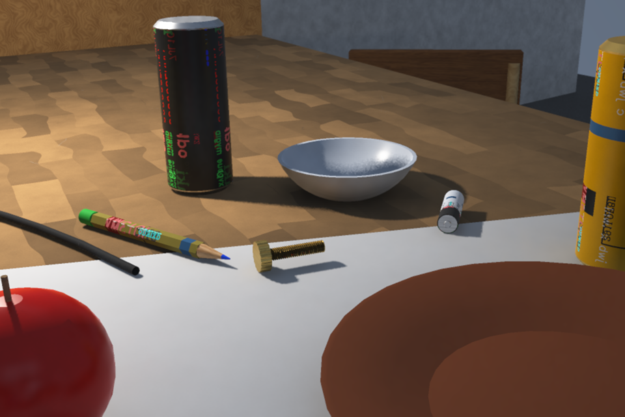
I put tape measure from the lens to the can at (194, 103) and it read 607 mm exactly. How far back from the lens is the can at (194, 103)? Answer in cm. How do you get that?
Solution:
Distance = 60.7 cm, as given
There's nothing to calculate: the depth is 60.7 cm.
